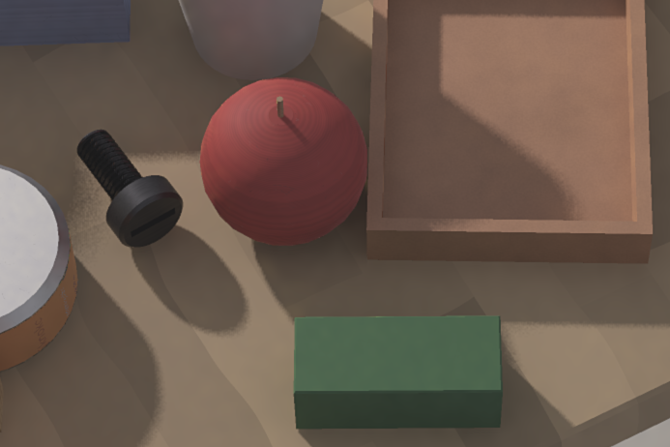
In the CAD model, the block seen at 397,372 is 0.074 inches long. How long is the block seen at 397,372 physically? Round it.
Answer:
About 3 inches, going by the photo. Is 0.074 inches a typo?
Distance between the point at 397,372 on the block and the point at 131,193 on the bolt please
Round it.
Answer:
Just about 5 inches.
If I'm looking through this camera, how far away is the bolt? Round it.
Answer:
Approximately 39 inches.
